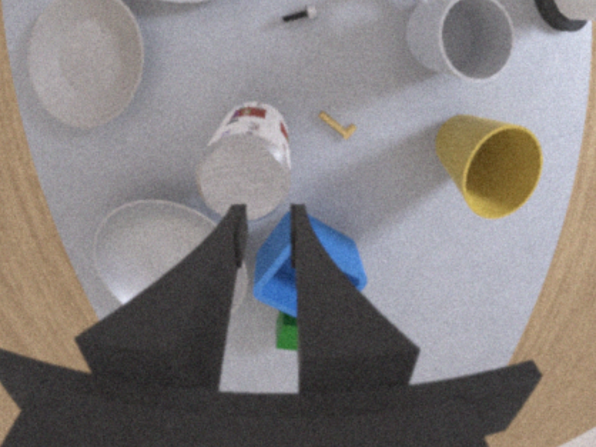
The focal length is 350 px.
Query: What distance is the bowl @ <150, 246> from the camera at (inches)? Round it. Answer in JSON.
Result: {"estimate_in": 16}
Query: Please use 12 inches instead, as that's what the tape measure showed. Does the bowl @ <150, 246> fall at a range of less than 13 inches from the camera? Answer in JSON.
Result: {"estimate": true}
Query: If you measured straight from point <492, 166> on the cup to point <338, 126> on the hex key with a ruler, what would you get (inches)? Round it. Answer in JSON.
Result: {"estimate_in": 5}
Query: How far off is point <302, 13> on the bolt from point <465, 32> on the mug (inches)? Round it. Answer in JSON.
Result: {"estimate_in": 5}
